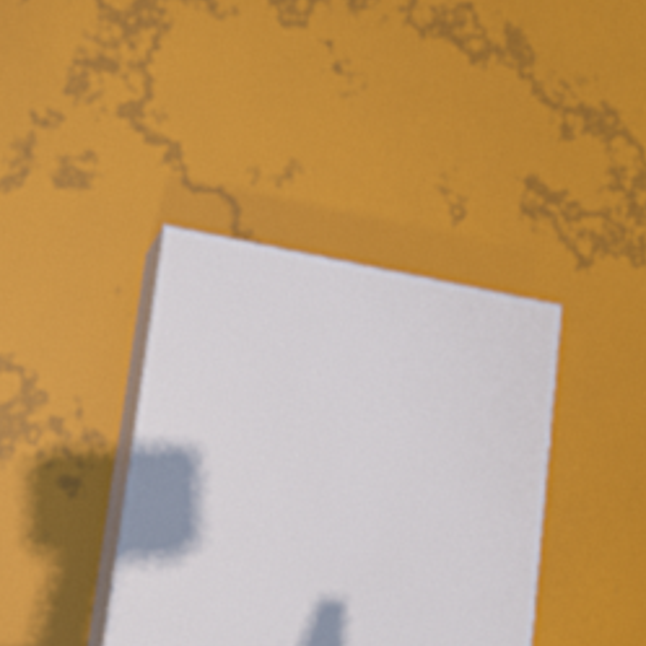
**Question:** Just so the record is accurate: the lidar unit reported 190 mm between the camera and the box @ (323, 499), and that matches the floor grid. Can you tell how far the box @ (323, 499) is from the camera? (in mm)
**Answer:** 190 mm

